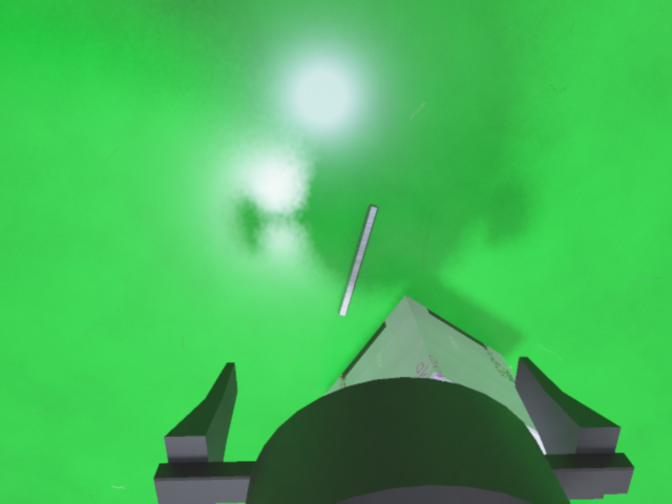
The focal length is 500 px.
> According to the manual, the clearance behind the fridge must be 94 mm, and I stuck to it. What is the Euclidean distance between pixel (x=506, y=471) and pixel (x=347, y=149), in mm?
~158 mm
